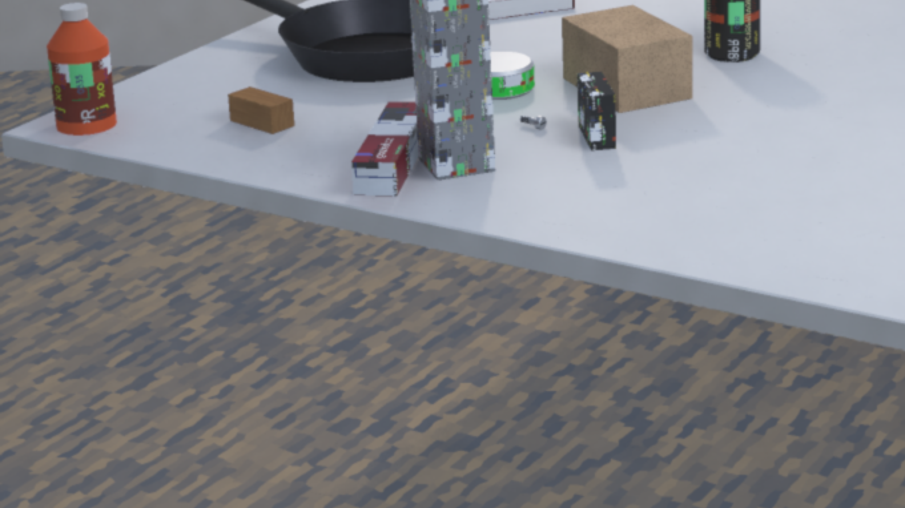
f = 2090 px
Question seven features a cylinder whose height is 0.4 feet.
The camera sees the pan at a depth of 8.9 feet.
